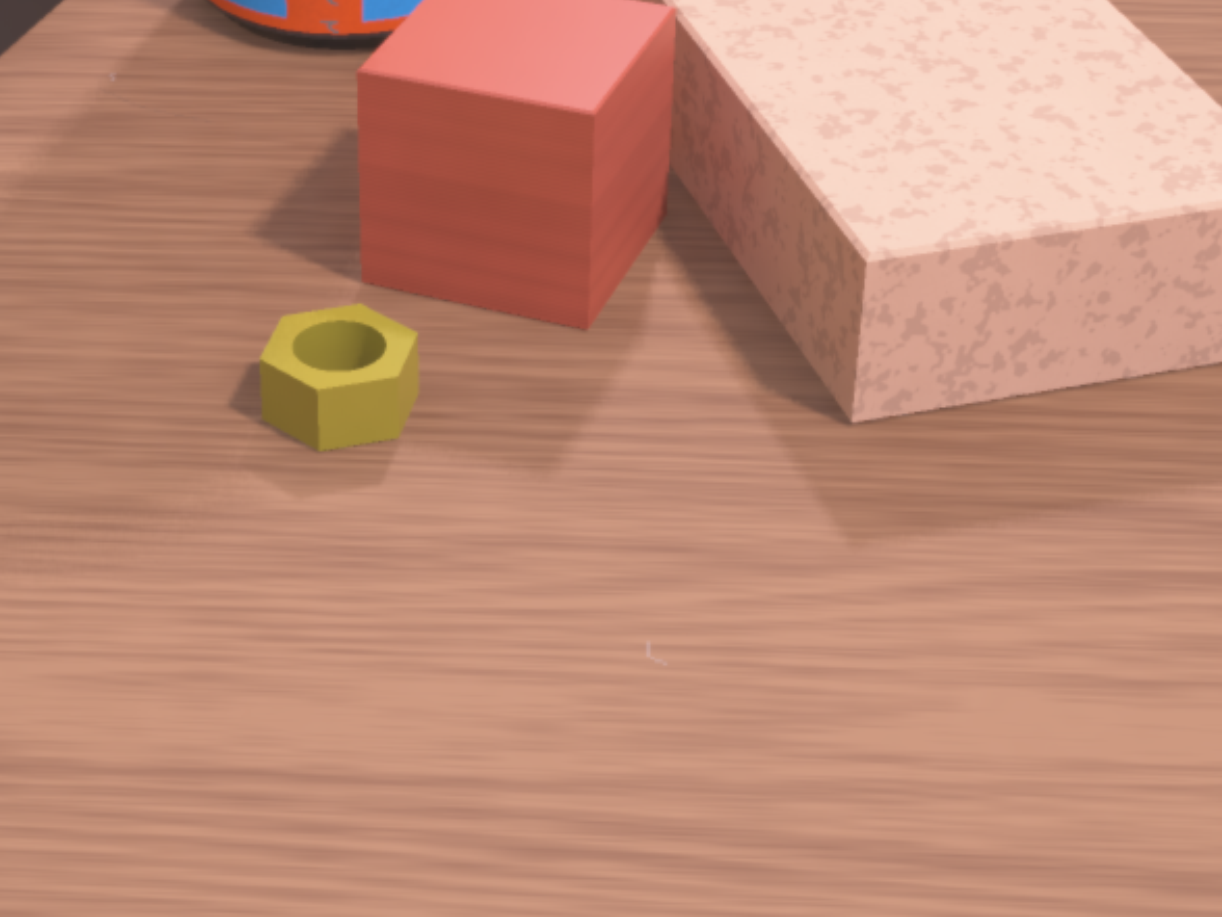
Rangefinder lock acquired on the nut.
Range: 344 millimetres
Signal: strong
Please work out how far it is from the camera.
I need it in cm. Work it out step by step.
Depth = 34.4 cm (from the question)
So the depth is 34.4 cm.
